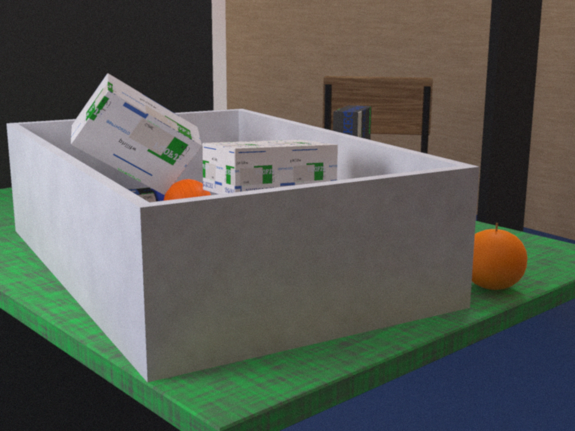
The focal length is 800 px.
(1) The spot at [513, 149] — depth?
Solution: 122.9 in.
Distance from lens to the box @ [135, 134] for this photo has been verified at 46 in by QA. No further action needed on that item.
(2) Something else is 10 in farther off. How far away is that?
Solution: 56 in.
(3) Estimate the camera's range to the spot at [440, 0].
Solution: 172.6 in.
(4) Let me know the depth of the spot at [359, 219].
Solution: 32.5 in.
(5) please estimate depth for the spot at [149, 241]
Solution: 28.1 in.
